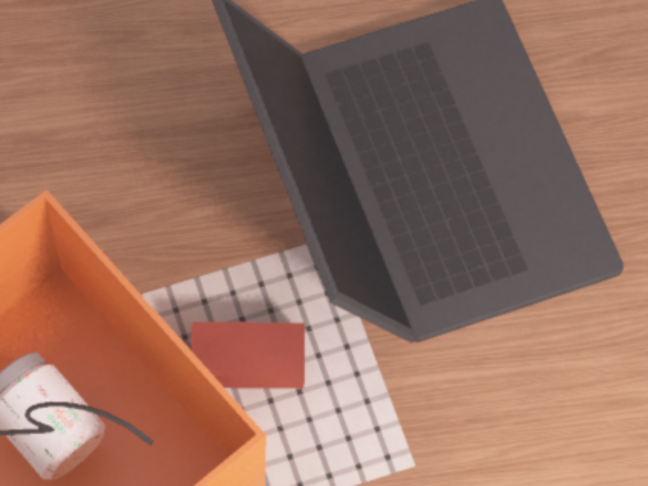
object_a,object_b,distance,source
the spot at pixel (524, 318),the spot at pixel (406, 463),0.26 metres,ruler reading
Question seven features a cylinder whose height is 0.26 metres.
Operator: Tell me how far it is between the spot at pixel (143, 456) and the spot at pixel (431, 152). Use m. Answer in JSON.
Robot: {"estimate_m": 0.58}
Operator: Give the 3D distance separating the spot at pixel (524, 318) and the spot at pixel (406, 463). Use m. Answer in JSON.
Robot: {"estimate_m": 0.26}
